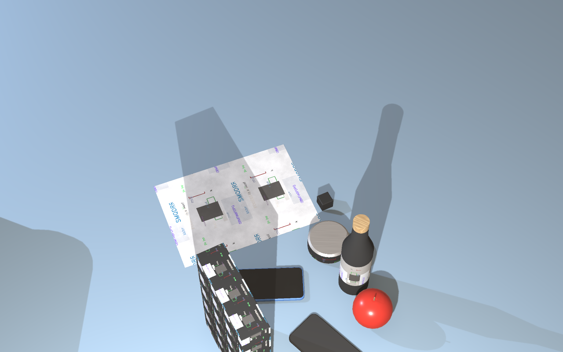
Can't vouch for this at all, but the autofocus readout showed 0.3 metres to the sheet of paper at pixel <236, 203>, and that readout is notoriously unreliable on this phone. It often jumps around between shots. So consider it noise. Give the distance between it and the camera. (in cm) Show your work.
Actual span ≈ 29.6 cm
Edges: (169, 227), (301, 181)
Span in pixels = sqrt((301 - 169)^2 + (227 - 181)^2) = 140 px
Focal length ≈ 950 px
Distance = focal length * actual span / span in pixels = 950 * 29.6 / 140 = 200.9 cm
